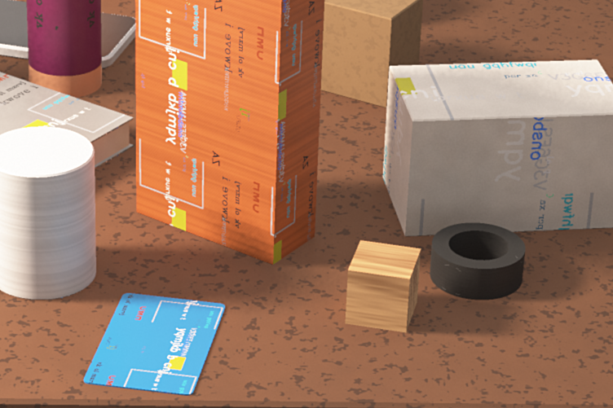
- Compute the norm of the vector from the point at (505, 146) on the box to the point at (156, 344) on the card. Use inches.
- 8.9 in
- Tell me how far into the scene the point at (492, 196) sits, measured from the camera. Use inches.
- 45.3 in
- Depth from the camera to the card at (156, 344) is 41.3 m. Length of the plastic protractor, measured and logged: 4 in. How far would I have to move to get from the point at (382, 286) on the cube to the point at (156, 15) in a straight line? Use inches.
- 7.4 in
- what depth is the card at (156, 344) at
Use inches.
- 41.3 m can't be right. It looks like about 41.3 in.
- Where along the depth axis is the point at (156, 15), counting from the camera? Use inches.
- 43.4 in
